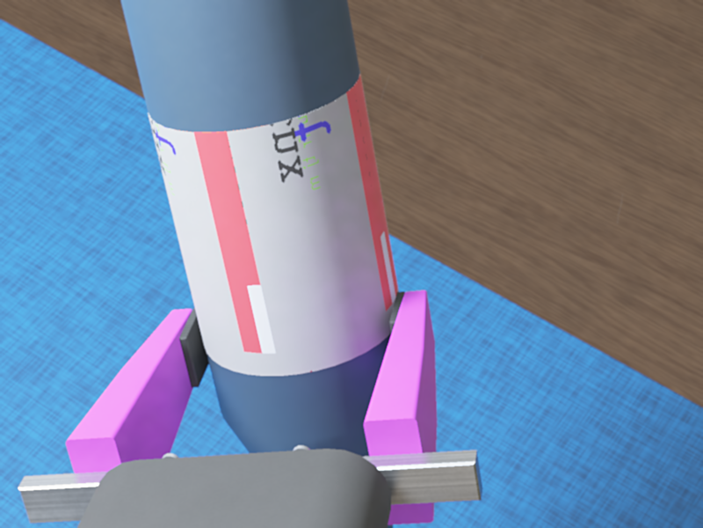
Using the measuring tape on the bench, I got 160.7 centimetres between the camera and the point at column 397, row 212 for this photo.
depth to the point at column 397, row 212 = 160.7 centimetres
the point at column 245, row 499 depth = 33.5 centimetres
